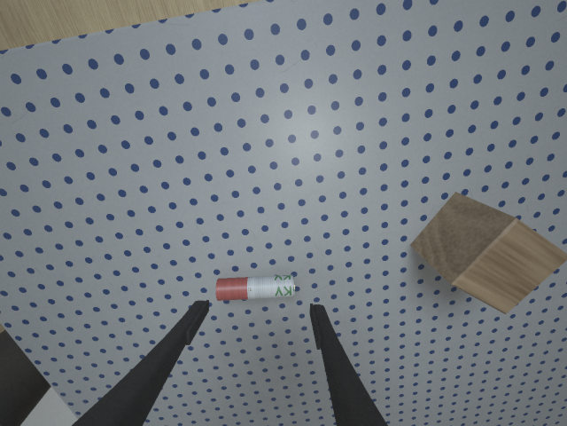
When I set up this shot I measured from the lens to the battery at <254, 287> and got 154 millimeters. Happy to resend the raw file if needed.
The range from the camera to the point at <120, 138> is 129 millimeters.
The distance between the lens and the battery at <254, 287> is 154 millimeters.
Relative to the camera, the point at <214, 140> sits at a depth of 132 millimeters.
